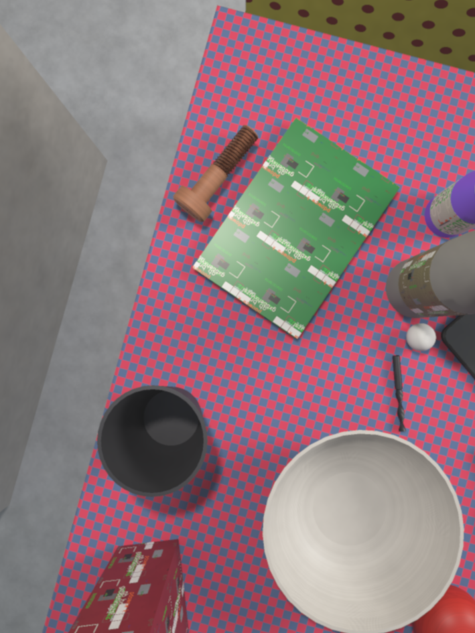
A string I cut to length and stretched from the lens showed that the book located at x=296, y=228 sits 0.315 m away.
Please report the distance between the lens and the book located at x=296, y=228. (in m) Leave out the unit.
0.315
